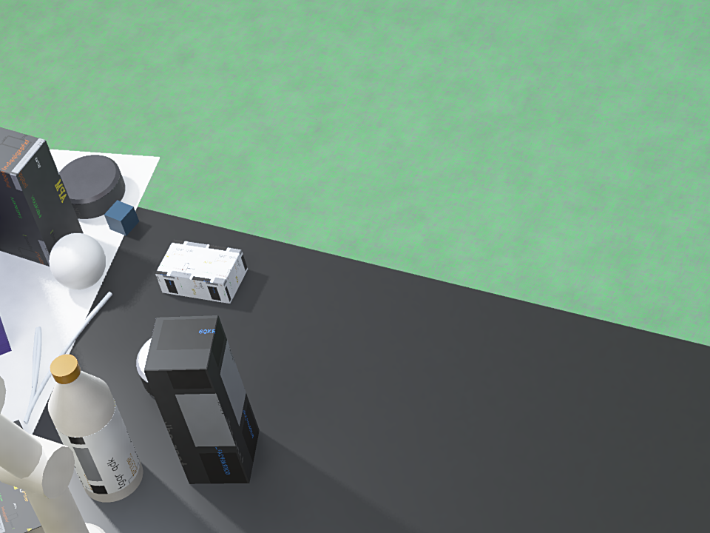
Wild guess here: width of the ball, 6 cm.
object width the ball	7 cm
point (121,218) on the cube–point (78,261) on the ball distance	11 cm
